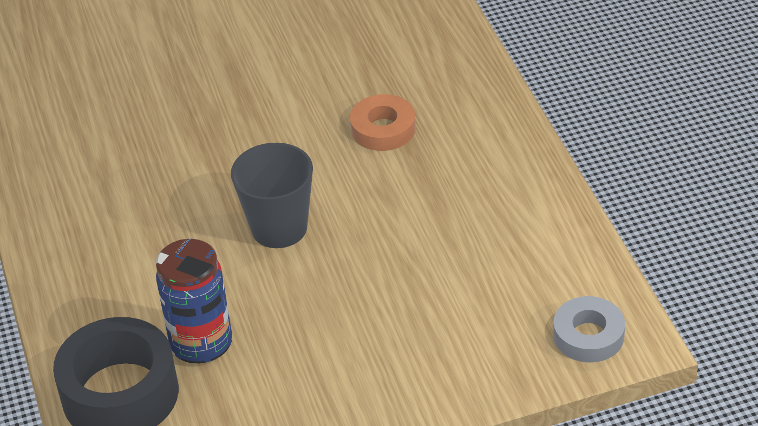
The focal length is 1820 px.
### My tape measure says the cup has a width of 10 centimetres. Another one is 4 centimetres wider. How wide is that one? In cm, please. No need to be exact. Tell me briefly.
Going by the figure you gave, it's 14 centimetres.

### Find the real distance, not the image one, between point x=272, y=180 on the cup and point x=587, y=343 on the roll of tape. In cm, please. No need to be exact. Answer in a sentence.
The 3D distance between point x=272, y=180 on the cup and point x=587, y=343 on the roll of tape comes to 52 centimetres.

